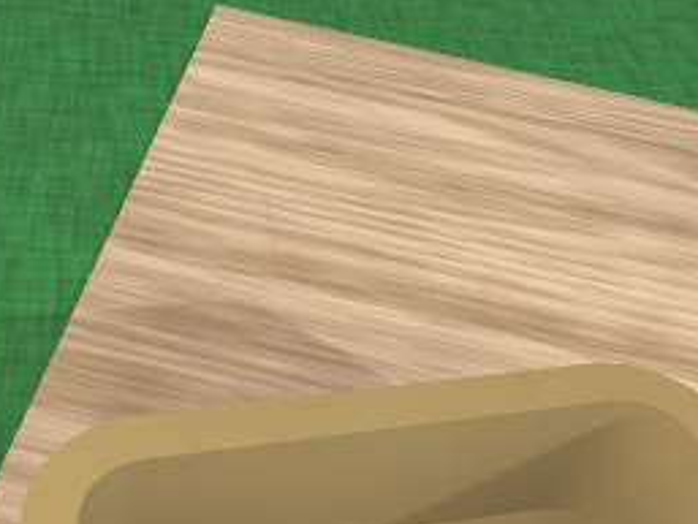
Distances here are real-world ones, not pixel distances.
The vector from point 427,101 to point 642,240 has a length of 67 millimeters.
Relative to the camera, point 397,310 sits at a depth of 213 millimeters.
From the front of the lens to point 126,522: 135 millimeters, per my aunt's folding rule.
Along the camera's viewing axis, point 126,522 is 135 millimeters out.
